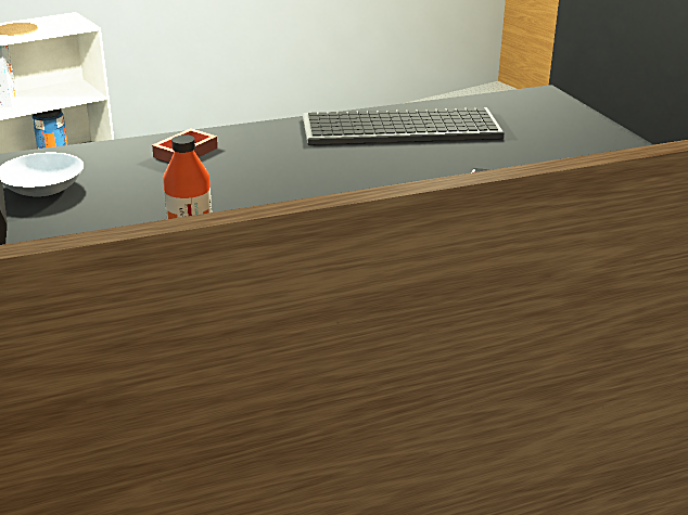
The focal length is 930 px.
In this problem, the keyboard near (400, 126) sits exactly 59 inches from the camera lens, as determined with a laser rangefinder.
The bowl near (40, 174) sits 53 inches from the camera.
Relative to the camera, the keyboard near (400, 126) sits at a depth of 59 inches.
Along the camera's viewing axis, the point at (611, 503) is 33 inches out.
